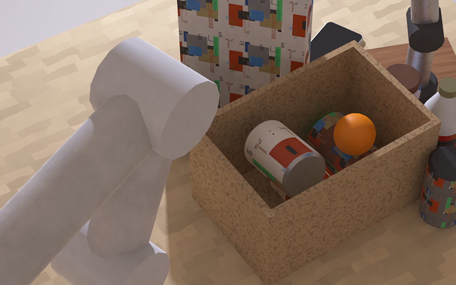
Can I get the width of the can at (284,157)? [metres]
0.07m
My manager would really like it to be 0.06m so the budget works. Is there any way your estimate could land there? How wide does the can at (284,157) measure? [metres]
0.07m
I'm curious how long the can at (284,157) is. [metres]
0.12m
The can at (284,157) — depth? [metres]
1.58m
